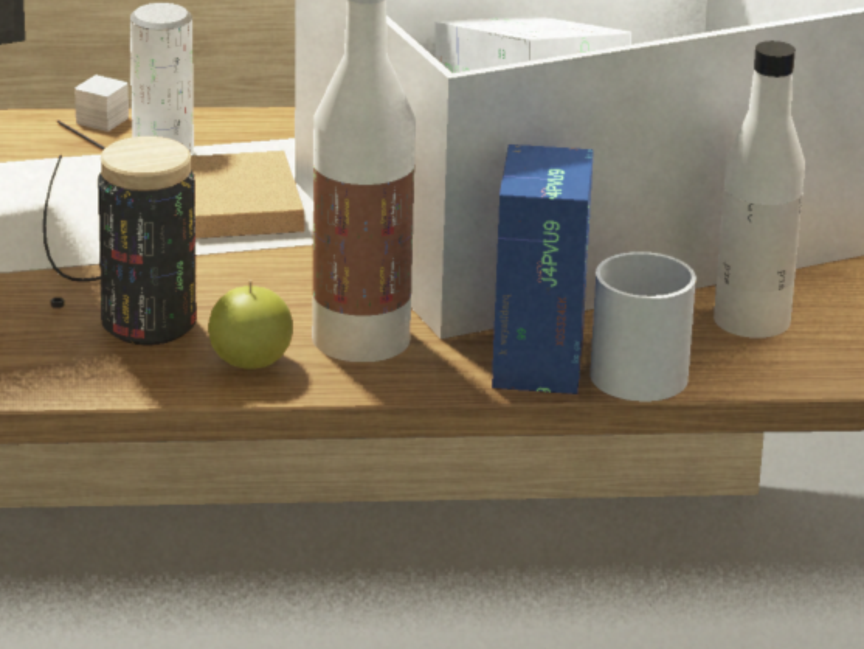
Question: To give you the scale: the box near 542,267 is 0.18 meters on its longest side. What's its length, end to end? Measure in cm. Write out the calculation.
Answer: Physical size ≈ 18.0 cm (your figure)
Answer: 18.0 cm
